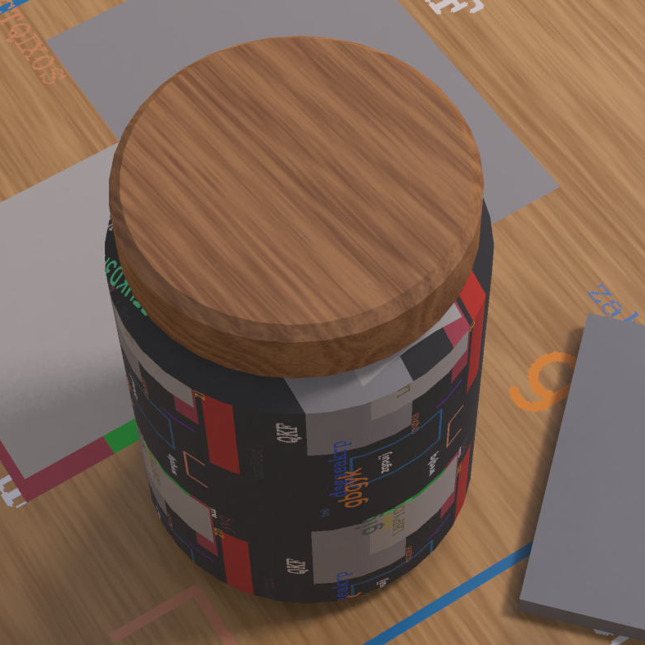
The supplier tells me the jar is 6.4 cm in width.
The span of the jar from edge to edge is 6.4 cm.
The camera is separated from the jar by 31 cm.
